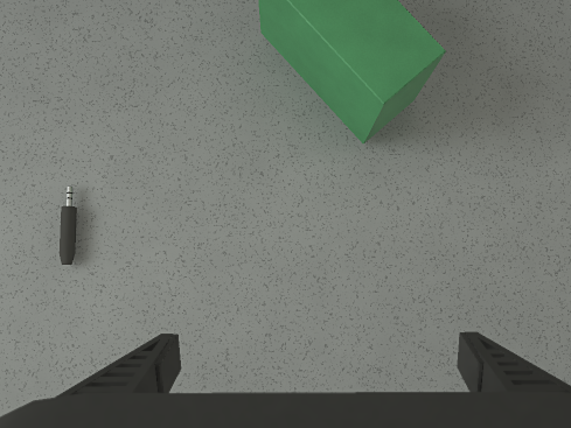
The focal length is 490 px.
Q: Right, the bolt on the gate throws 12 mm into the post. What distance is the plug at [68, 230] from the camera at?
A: Approx. 324 mm
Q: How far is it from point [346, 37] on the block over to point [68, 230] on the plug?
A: Approx. 210 mm
